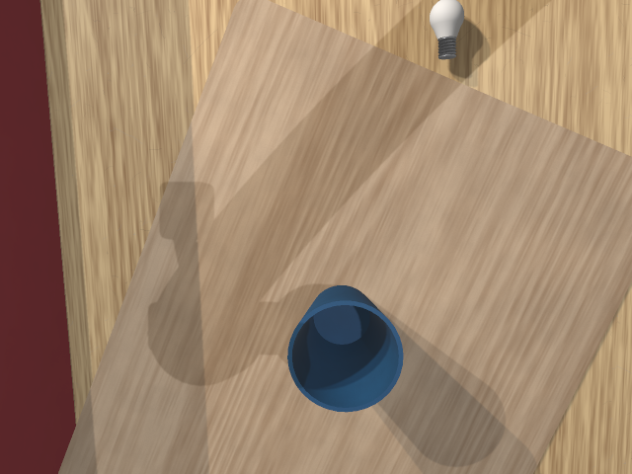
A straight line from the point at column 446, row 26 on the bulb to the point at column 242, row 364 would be 12.5 inches long.
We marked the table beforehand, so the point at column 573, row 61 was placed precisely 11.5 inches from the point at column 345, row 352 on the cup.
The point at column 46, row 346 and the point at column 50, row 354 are 0.8 inches apart.
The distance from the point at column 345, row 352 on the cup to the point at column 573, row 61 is 11.5 inches.
